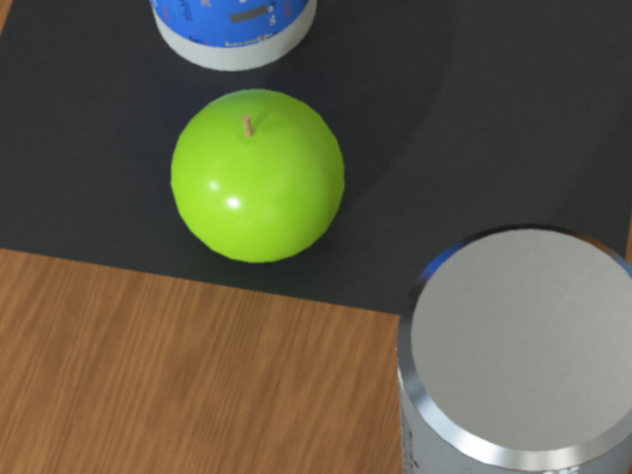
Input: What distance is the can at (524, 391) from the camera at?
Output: The depth is 38.5 centimetres.
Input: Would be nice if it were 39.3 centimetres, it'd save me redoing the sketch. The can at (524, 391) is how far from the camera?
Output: That's 38.5 centimetres.
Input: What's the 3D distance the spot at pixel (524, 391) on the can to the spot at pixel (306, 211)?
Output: Roughly 13.4 centimetres in a straight line.
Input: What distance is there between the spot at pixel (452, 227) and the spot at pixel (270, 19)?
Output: Around 10.3 centimetres, point to point.
